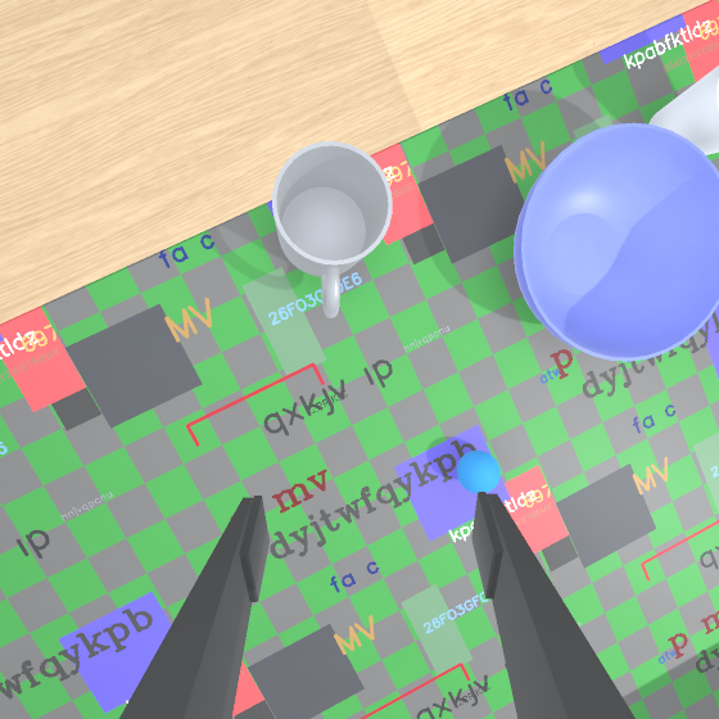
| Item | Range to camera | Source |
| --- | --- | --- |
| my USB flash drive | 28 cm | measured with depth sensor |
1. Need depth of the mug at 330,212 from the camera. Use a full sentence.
Relative to the camera, the mug at 330,212 sits at a depth of 43.6 cm.
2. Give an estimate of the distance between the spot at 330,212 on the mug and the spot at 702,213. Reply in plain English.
Straight-line distance, the spot at 330,212 on the mug to the spot at 702,213: 32.9 cm.
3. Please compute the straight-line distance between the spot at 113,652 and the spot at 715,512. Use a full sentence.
Taking depth into account, the spot at 113,652 and the spot at 715,512 are 61.8 cm apart.
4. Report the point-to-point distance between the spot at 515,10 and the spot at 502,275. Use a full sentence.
The straight-line distance between the spot at 515,10 and the spot at 502,275 is 119.6 cm.
